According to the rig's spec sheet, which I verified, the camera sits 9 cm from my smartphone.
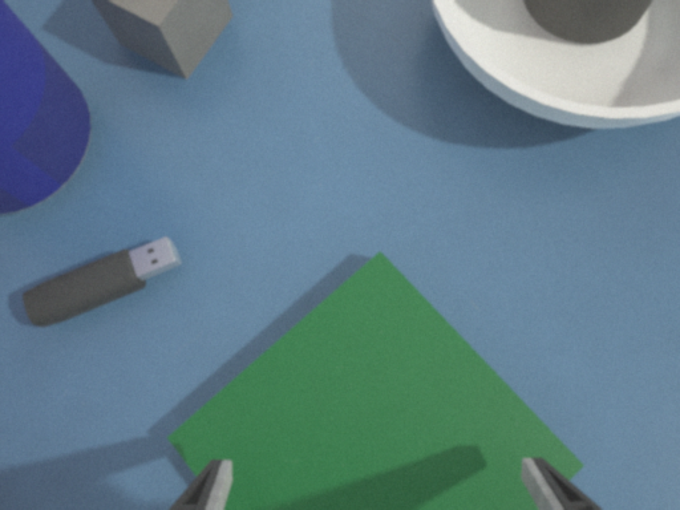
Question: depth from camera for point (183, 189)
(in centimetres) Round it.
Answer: around 19 cm

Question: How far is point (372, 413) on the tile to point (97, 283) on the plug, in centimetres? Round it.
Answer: around 8 cm

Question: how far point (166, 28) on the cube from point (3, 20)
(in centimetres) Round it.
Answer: around 4 cm

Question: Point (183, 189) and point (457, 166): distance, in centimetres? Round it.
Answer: around 9 cm

